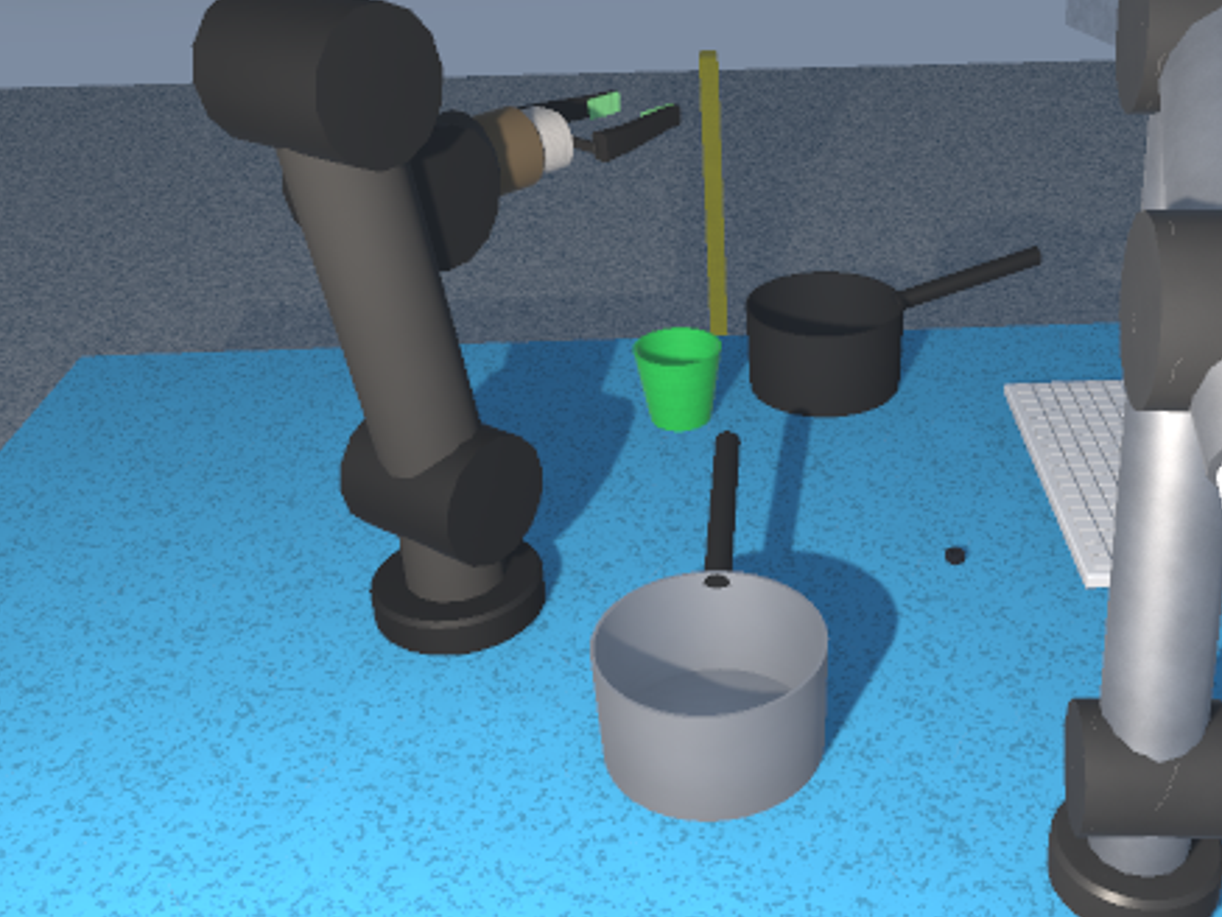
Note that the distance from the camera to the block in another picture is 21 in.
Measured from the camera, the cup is 57 in away.
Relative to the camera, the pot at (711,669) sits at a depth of 44 in.
